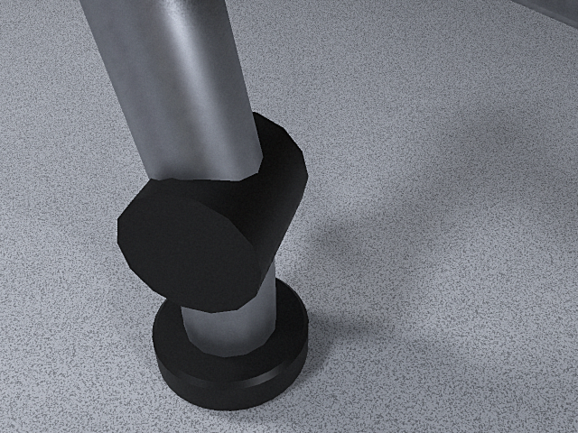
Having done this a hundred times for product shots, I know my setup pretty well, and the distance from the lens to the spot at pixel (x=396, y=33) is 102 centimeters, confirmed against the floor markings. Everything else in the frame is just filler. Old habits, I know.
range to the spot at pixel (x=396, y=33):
102 centimeters.
